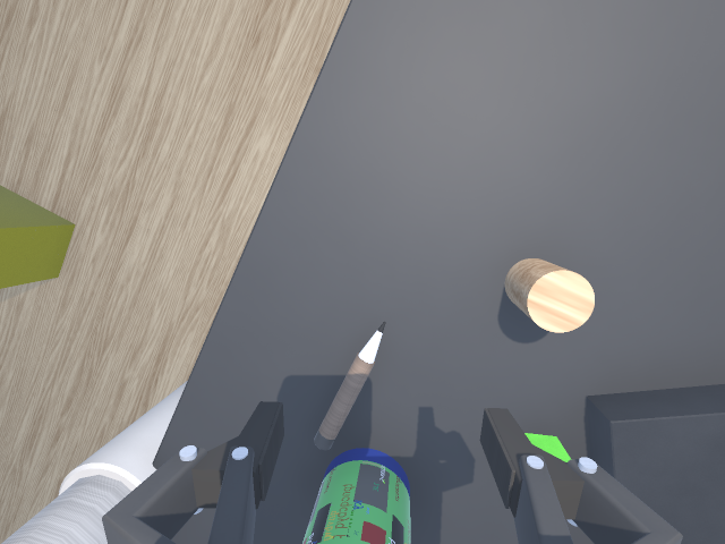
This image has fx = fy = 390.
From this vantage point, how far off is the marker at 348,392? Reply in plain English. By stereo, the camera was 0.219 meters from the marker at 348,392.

The marker at 348,392 is at a depth of 0.219 meters.

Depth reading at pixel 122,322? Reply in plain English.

Pixel 122,322 sits 1.077 meters from the camera.

